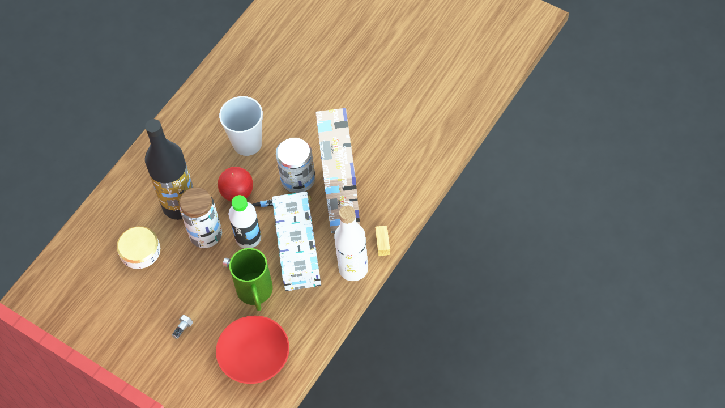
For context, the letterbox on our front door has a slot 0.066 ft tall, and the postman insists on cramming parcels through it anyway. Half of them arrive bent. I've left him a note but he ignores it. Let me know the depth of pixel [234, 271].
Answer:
I'd say 8.3 ft.
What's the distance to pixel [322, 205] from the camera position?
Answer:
Estimated at 8.8 ft.
